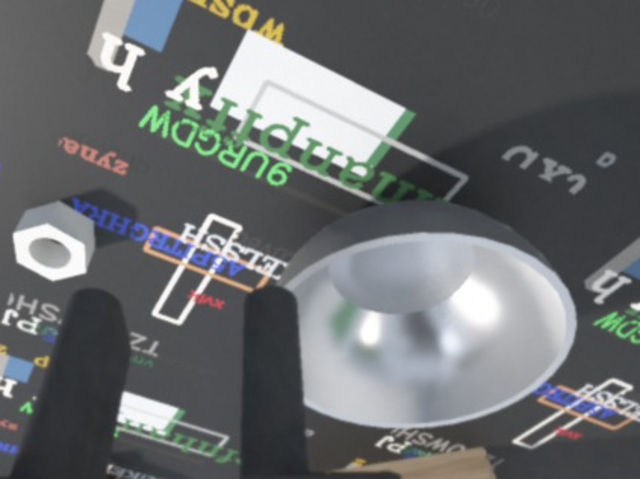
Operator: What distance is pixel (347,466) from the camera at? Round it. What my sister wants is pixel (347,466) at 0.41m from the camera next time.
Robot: Roughly 0.35m.
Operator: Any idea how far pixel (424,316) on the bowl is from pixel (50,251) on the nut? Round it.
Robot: Roughly 0.15m.
